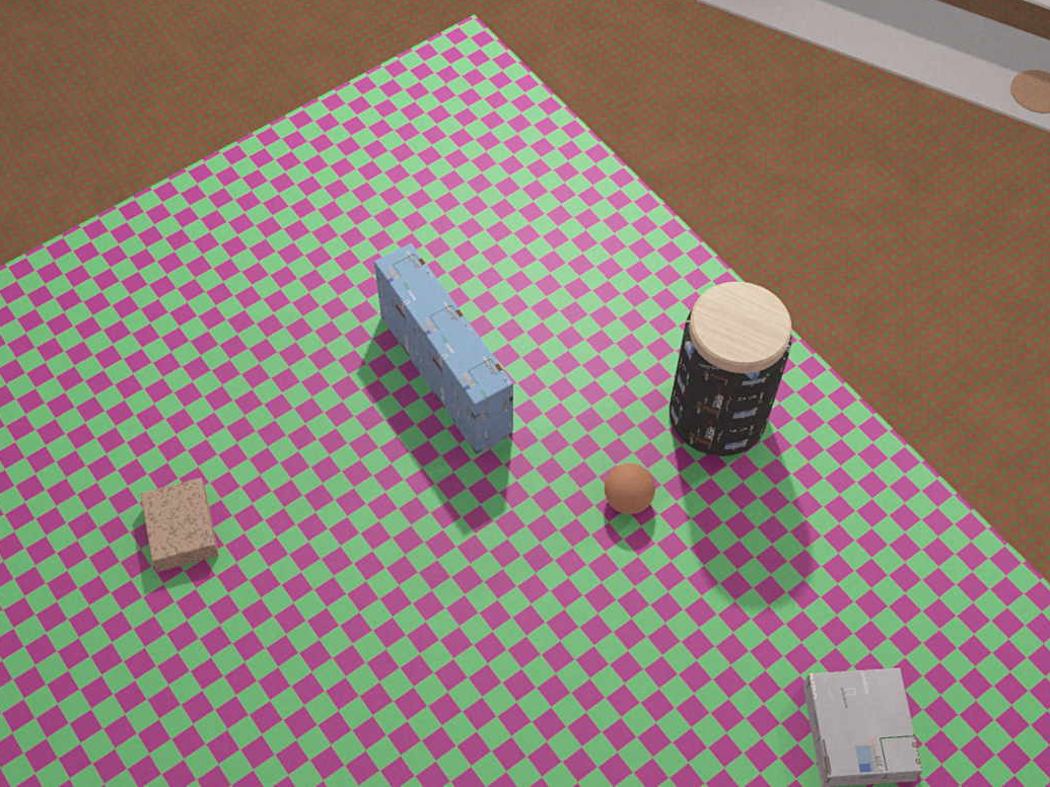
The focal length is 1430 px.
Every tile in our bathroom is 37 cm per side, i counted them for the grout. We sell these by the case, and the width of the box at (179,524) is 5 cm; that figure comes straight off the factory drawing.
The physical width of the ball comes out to 4 cm.
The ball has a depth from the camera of 112 cm.
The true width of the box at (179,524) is 5 cm.
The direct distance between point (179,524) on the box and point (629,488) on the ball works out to 35 cm.
